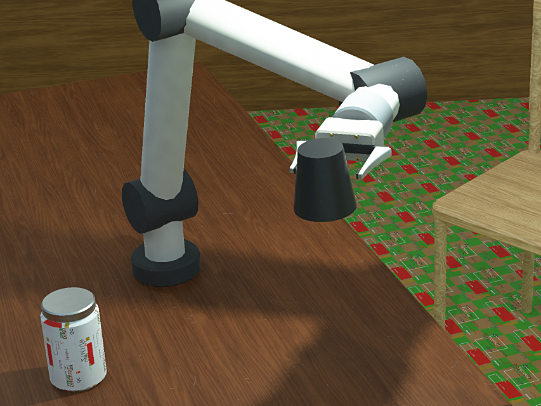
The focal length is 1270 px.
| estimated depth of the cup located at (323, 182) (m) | 1.55 |
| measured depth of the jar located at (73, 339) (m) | 1.77 |
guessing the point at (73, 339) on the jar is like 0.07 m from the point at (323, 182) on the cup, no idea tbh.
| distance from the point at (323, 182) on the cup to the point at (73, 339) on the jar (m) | 0.45 |
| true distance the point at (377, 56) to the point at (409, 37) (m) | 0.13 |
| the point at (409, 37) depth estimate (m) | 4.57 |
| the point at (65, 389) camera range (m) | 1.8 |
